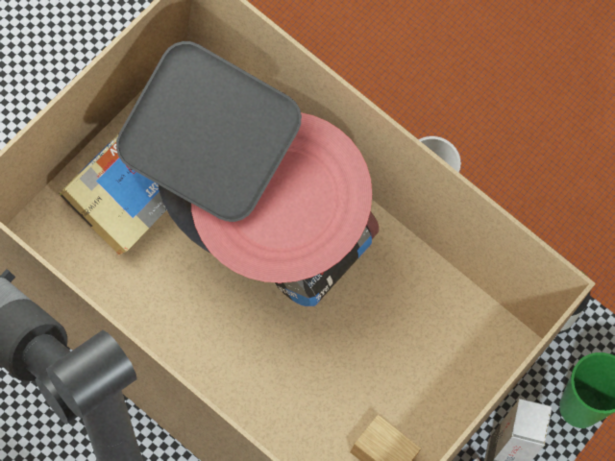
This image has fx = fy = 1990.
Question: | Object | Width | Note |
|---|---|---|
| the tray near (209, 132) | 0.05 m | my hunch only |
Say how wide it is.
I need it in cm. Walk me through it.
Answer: Distance from the camera: about 230.9 cm
Endpoints: (141, 93), (276, 169)
Apparent size = sqrt((276 - 141)^2 + (169 - 93)^2) = 155 px
True size = distance from the camera * apparent size / focal length = 230.9 * 155 / 1990 = 18.0 cm
